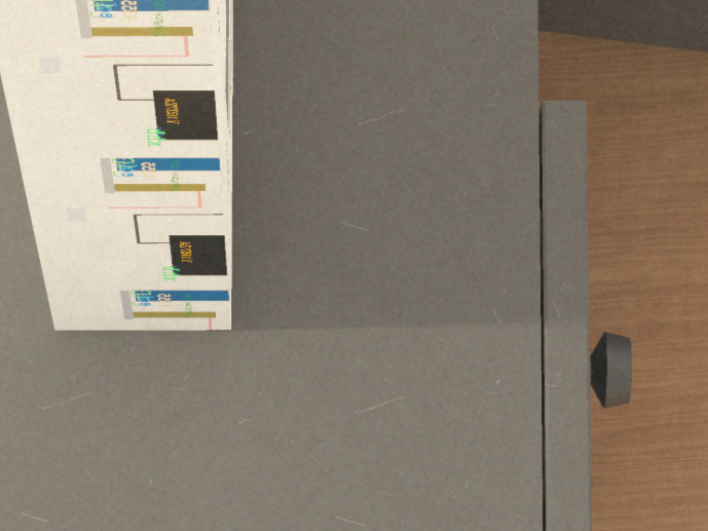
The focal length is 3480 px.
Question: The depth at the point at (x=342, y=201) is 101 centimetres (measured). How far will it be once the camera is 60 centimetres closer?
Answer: 41 centimetres

